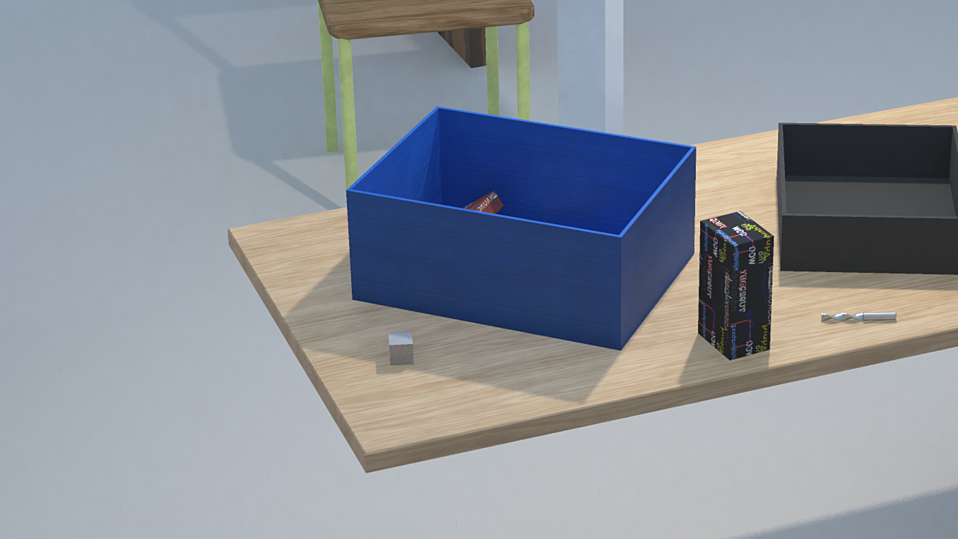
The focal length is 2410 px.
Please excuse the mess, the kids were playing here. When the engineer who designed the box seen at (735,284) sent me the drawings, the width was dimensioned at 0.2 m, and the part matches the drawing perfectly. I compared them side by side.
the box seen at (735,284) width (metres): 0.2
